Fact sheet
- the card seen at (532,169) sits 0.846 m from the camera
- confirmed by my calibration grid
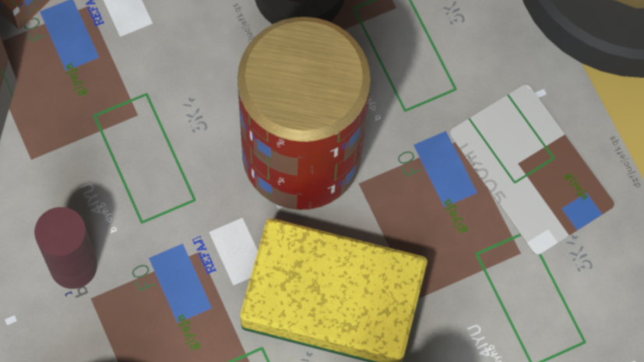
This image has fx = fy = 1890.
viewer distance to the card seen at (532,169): 0.846 m
